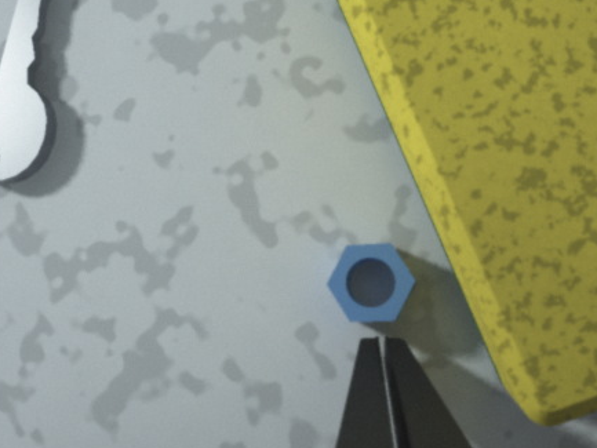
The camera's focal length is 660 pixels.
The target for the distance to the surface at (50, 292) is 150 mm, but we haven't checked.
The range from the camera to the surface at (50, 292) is 129 mm.
